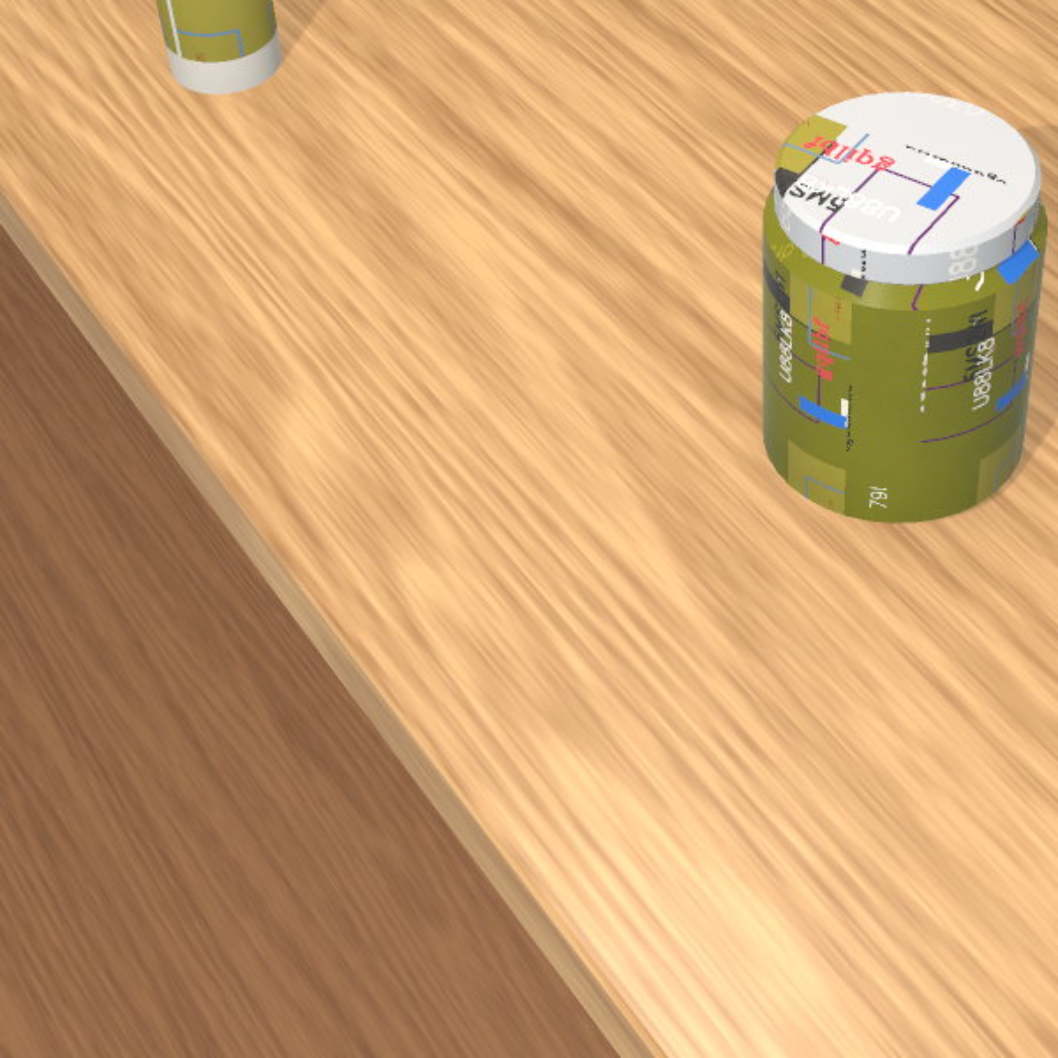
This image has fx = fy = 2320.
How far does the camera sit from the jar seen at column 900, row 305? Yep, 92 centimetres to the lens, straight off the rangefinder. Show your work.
Distance = 92.0 cm (given)
No estimate is needed, so the answer is 92.0 cm.
